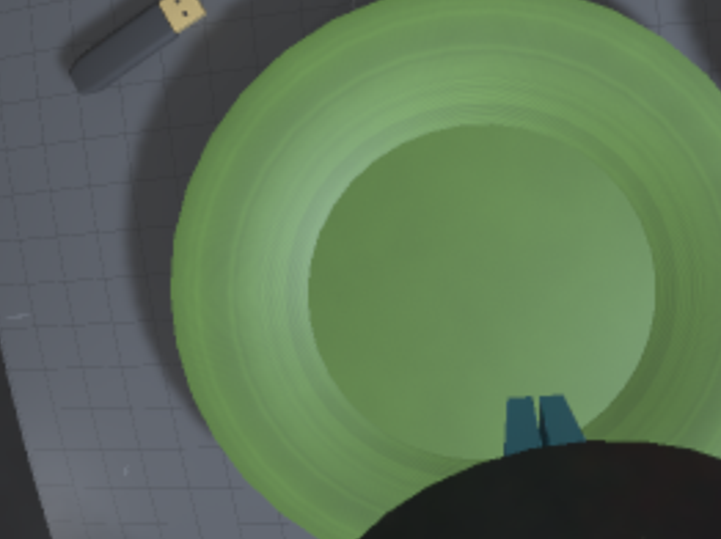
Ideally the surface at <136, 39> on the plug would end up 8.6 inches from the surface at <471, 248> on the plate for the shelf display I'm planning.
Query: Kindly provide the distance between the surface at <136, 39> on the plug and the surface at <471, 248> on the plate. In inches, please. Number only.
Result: 5.2
